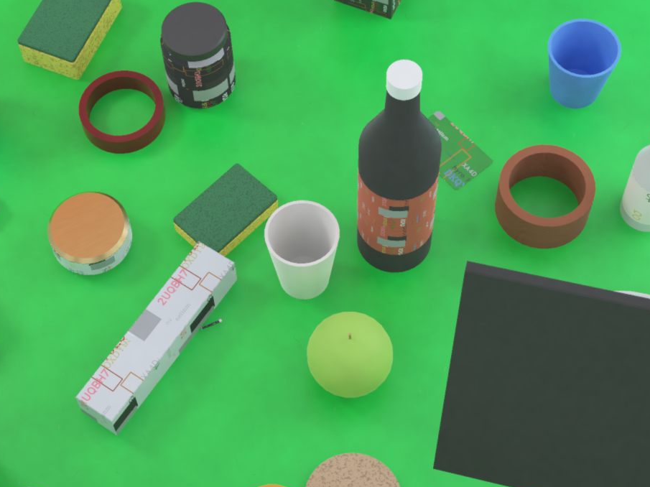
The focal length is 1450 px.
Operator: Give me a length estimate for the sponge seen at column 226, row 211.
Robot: 0.1 m
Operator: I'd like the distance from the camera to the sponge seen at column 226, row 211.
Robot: 1.5 m
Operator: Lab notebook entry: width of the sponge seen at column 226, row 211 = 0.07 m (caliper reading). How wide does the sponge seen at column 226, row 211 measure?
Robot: 0.07 m
